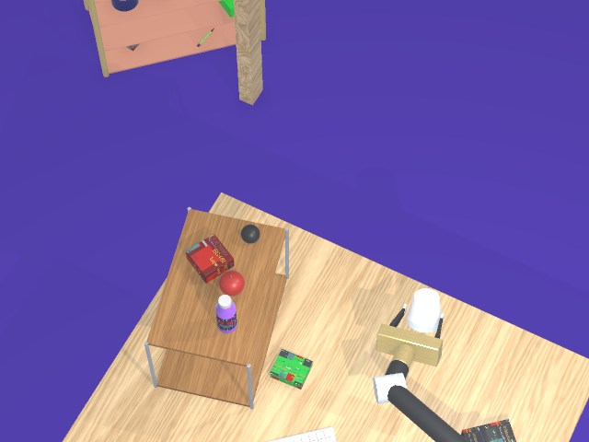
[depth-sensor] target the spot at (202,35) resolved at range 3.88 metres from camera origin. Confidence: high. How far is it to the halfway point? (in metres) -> 1.94
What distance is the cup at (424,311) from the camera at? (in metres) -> 2.55
